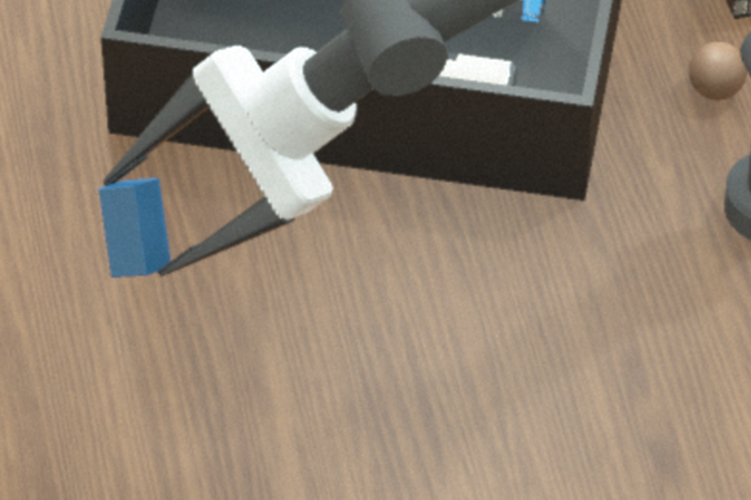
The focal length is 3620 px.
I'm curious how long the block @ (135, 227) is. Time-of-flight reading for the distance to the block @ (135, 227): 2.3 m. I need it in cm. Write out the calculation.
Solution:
Depth = 230.0 cm (your figure)
Opposite edges: (128, 180), (141, 275)
Span in pixels = sqrt((141 - 128)^2 + (275 - 180)^2) = 96 px
Actual span = depth * span in pixels / focal length = 230.0 * 96 / 3620 = 6.1 cm
